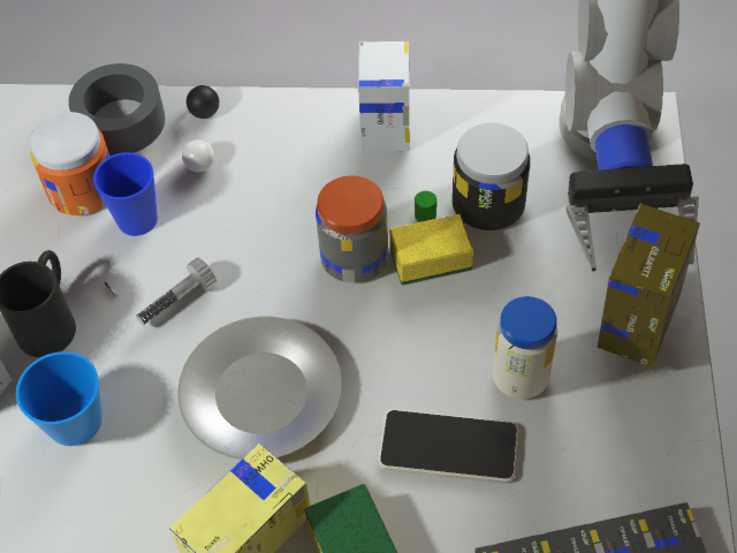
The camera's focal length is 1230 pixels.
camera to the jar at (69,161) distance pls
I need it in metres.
1.42 metres
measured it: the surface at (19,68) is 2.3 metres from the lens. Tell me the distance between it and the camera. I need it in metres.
2.3 metres
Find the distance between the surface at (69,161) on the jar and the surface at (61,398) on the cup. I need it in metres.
0.25 metres
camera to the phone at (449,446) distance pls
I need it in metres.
1.19 metres
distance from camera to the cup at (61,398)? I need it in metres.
1.24 metres
